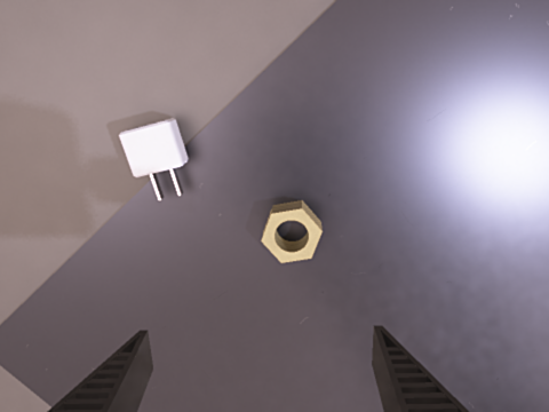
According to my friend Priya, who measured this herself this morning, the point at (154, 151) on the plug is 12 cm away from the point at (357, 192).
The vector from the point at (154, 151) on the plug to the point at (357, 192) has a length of 12 cm.
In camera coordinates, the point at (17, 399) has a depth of 34.2 cm.
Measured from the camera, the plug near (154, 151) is 26.1 cm away.
